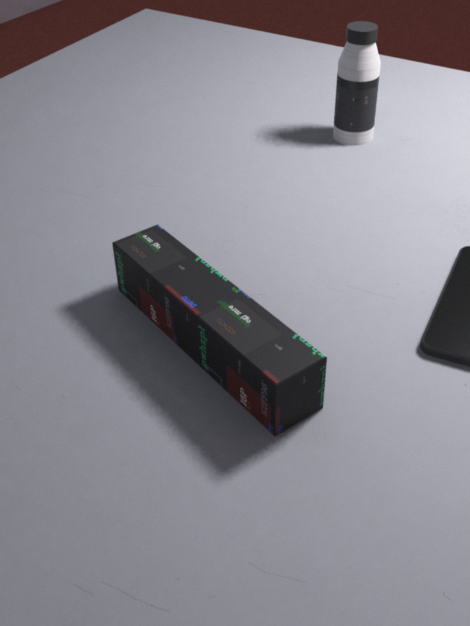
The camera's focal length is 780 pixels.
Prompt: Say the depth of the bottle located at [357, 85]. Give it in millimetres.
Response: About 778mm.

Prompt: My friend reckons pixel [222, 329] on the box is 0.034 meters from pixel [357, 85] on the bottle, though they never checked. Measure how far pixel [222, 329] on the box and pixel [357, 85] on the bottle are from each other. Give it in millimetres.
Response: roughly 375mm

